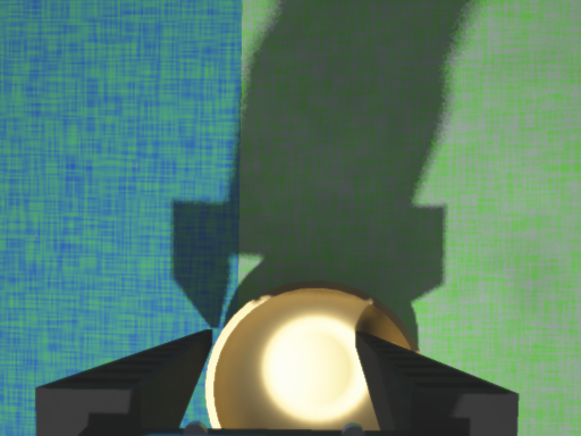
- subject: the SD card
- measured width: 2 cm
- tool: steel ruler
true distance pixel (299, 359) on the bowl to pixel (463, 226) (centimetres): 9.6
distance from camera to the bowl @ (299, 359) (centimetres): 15.3
